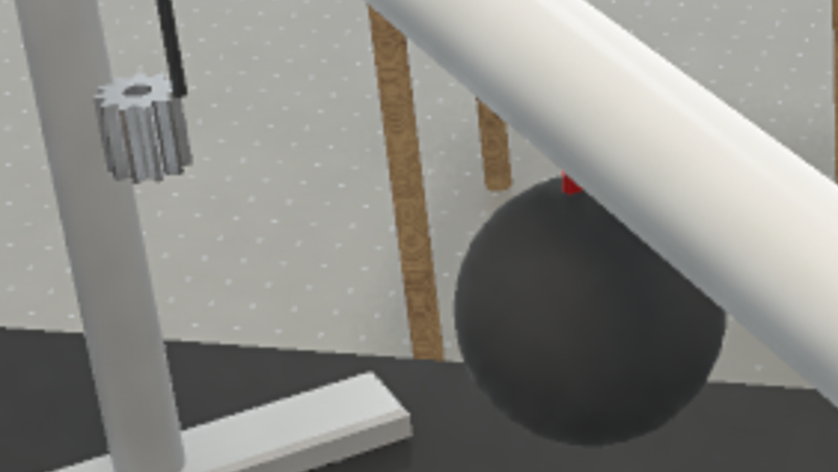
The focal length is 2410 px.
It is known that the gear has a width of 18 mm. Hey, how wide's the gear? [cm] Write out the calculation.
True span ≈ 1.8 cm, as given
No estimate is needed, so the answer is 1.8 cm.
